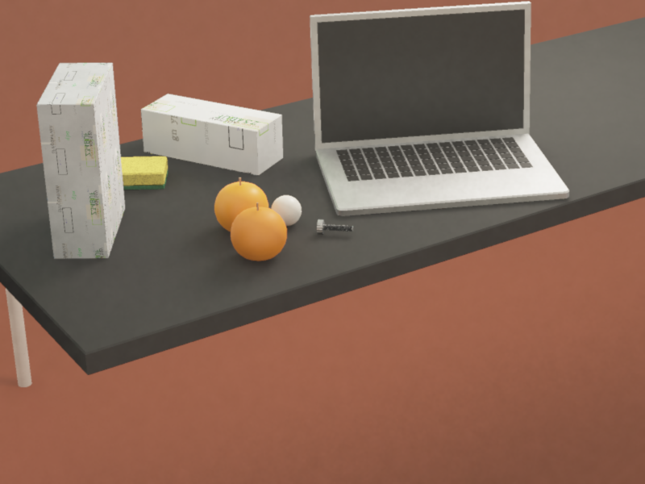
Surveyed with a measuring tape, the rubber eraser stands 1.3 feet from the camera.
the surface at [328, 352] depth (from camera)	10.3 feet.
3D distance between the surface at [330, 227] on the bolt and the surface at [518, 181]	1 foot.
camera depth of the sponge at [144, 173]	6.7 feet.
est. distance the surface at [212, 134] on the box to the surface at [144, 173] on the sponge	0.4 feet.
